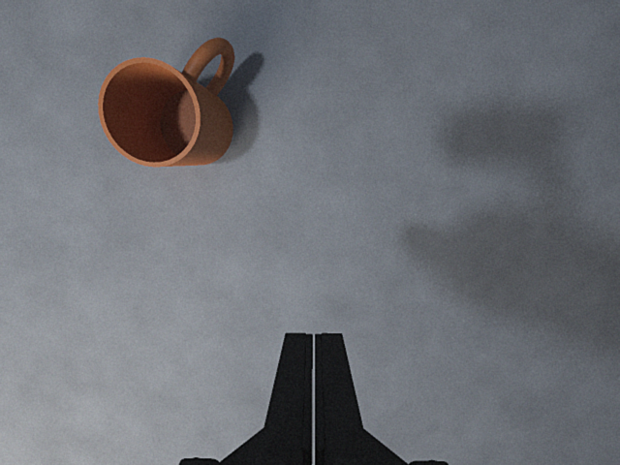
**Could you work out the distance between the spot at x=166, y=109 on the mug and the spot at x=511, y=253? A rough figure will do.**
About 35 cm

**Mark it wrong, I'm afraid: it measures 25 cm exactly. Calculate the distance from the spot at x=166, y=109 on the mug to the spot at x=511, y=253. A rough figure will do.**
25 cm

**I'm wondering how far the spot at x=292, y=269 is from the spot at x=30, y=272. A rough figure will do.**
About 19 cm

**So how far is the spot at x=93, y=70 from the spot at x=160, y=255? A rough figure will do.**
About 12 cm

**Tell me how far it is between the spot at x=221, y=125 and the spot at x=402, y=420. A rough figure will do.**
About 26 cm

